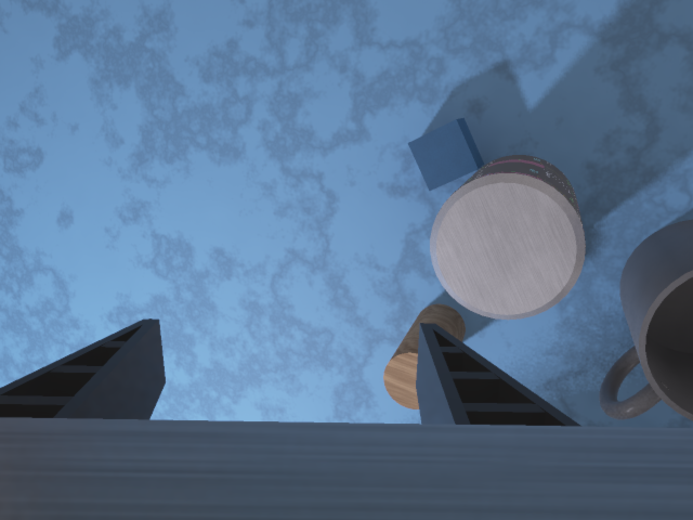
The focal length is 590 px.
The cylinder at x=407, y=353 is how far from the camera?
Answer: Approx. 339 millimeters.
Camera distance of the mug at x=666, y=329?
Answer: Approx. 371 millimeters.
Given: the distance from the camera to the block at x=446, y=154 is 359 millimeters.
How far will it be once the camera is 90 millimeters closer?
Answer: 269 millimeters.
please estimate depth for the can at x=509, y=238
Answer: Approx. 283 millimeters.
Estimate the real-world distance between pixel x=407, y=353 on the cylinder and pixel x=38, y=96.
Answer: Approx. 377 millimeters.
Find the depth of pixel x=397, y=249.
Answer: Approx. 419 millimeters.
